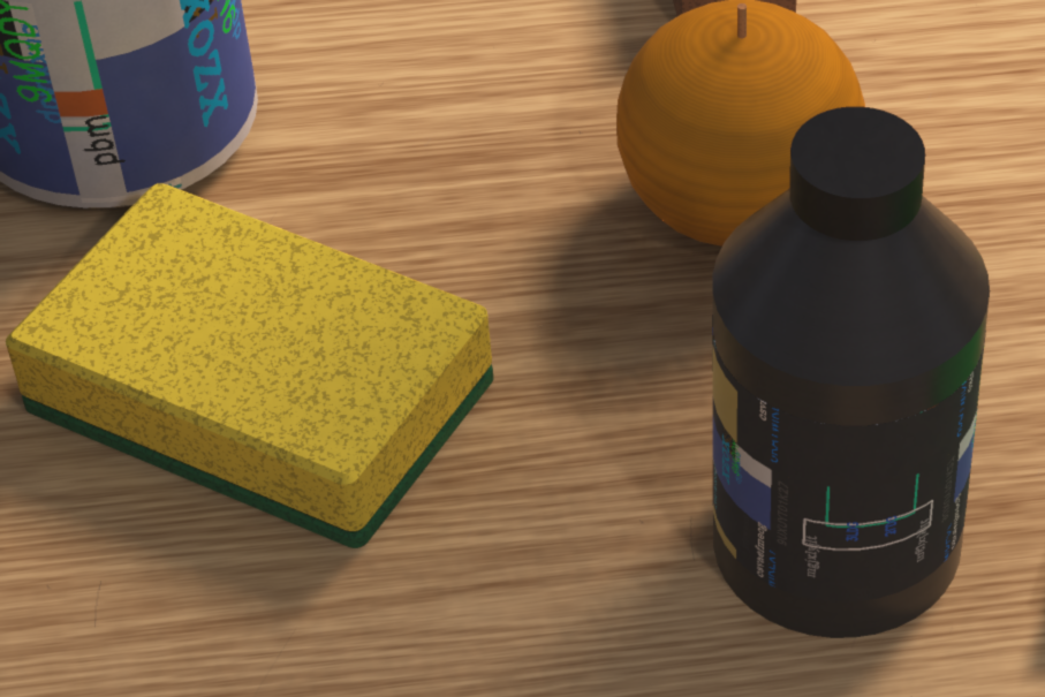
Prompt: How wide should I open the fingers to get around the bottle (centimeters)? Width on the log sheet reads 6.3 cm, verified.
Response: 6.3cm

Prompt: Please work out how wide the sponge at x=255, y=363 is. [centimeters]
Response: Around 7.4cm

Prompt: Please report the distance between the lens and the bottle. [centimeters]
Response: Around 59.5cm

